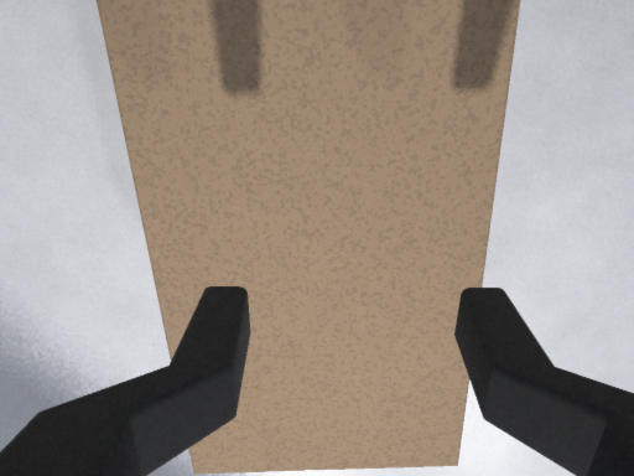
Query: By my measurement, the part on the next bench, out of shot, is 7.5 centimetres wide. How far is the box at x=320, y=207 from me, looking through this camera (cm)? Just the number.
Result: 13.9
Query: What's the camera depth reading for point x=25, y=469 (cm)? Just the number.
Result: 6.7
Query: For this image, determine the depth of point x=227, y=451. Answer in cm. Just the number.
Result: 18.1
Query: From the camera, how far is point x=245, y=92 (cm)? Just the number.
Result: 12.5
